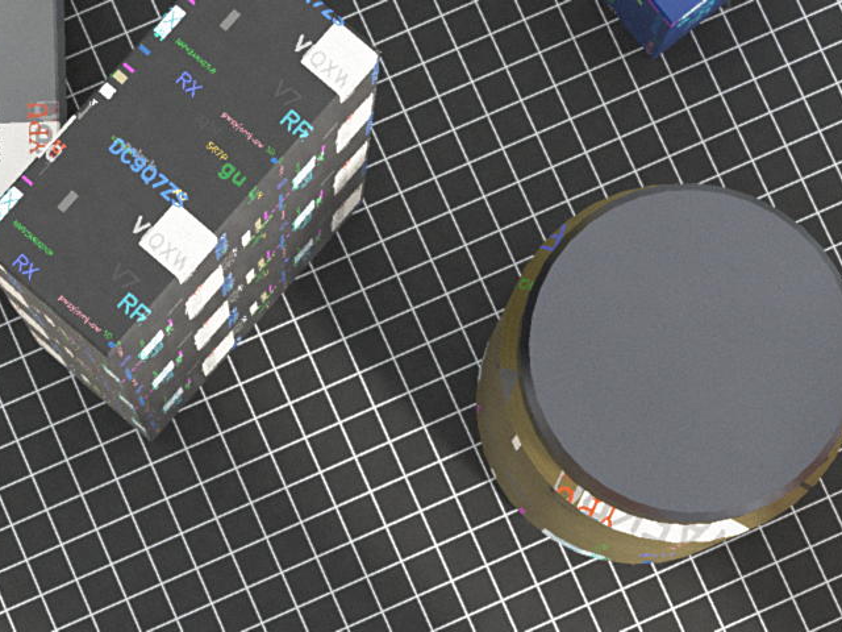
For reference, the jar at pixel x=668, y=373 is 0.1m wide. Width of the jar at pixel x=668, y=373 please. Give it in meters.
0.1m
